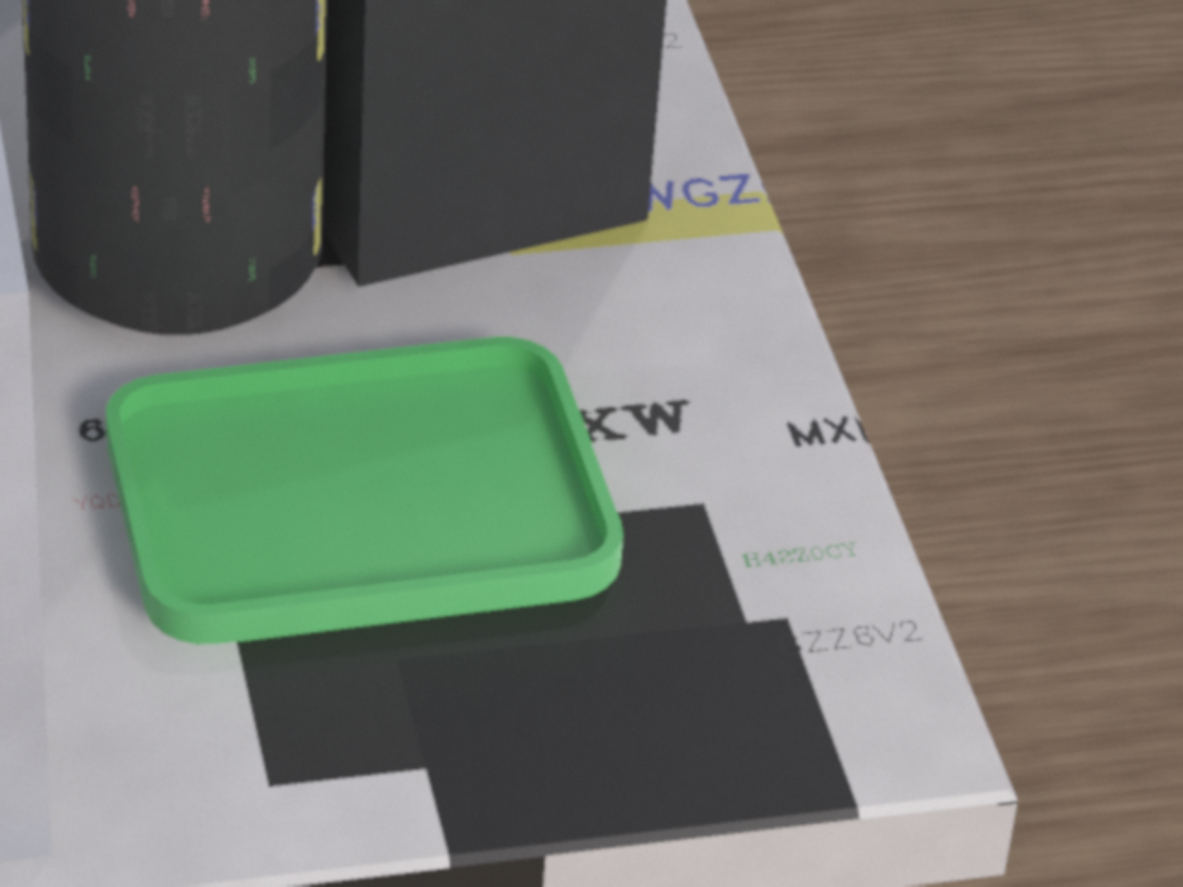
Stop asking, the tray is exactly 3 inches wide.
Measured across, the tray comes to 3 inches.
